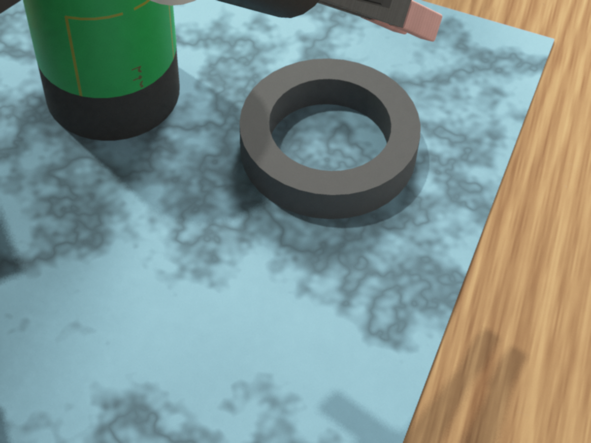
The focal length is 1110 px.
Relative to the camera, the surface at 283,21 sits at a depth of 0.77 meters.
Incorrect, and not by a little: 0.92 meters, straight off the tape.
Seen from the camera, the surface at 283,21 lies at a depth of 0.92 meters.
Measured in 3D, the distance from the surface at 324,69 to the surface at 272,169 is 0.11 meters.
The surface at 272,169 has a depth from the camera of 0.79 meters.
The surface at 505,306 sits 0.76 meters from the camera.
